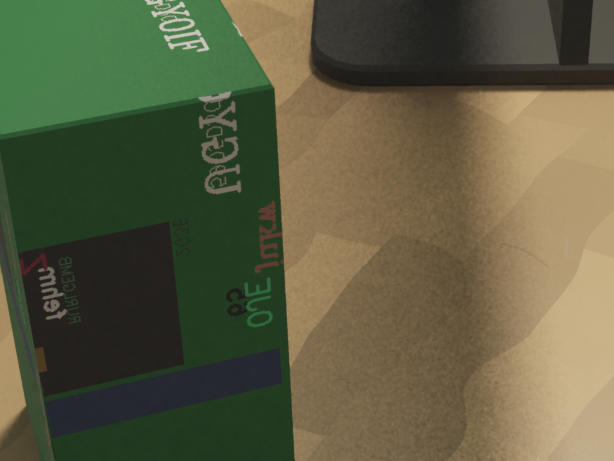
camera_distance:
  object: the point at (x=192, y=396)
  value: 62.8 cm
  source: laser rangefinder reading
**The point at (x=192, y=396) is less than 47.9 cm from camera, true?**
no

